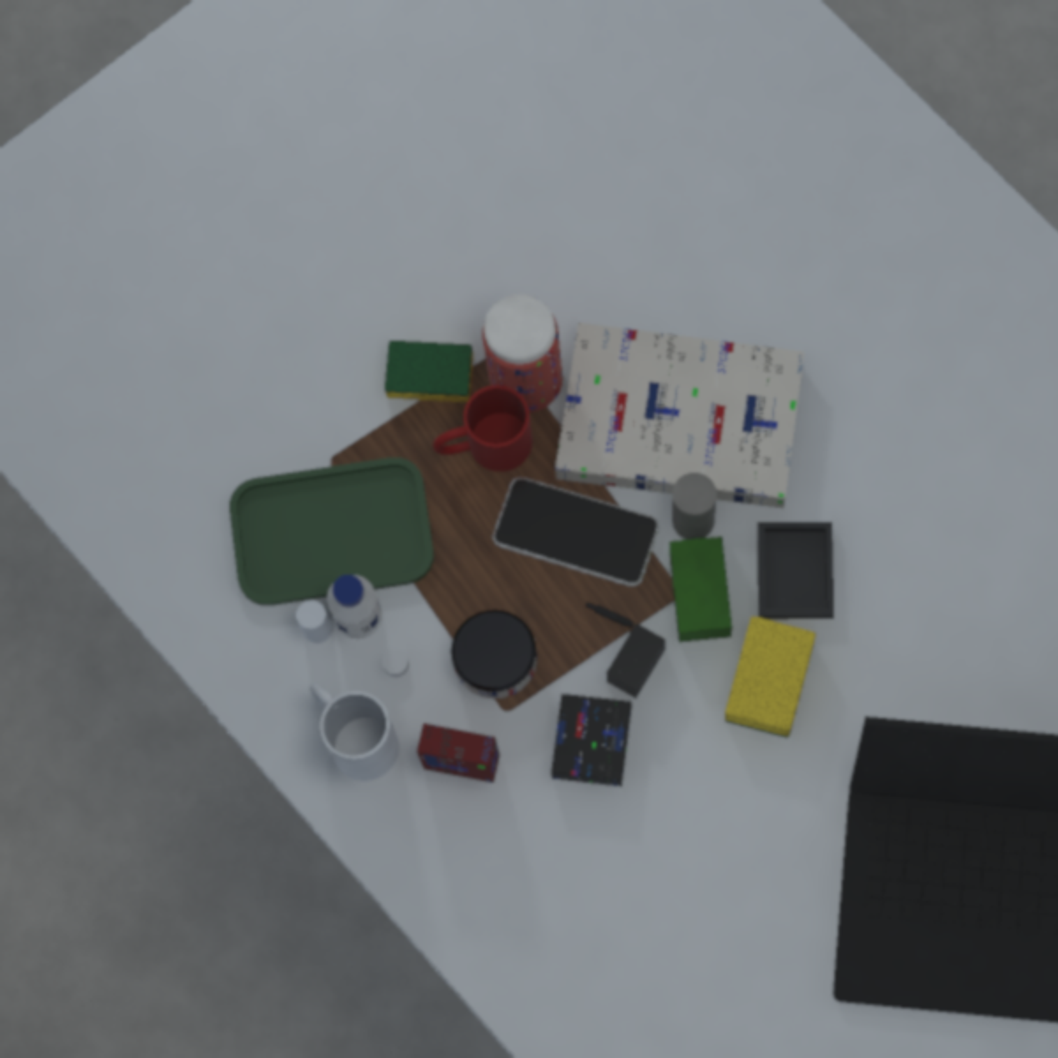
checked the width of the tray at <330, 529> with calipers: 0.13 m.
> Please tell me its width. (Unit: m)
0.13 m.
